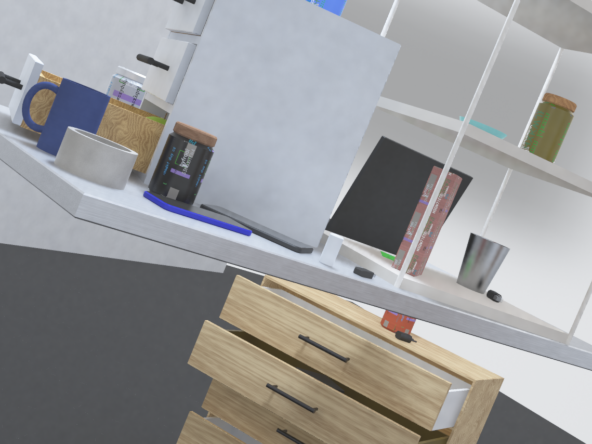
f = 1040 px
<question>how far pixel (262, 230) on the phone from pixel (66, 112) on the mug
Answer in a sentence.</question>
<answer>In the real scene, pixel (262, 230) on the phone and pixel (66, 112) on the mug are separated by 0.31m, point to point.</answer>
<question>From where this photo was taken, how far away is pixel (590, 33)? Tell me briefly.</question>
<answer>Along the camera's viewing axis, pixel (590, 33) is 1.66m out.</answer>
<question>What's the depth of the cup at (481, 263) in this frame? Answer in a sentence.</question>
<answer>The distance from the camera to the cup at (481, 263) is 1.76m.</answer>
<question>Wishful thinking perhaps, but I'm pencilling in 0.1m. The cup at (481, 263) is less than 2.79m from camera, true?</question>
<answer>yes</answer>
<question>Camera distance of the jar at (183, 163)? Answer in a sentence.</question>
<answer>Along the camera's viewing axis, the jar at (183, 163) is 1.37m out.</answer>
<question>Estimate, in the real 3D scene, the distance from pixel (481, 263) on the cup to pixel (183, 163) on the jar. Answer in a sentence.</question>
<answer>Going straight from pixel (481, 263) on the cup to pixel (183, 163) on the jar covers 0.62m.</answer>
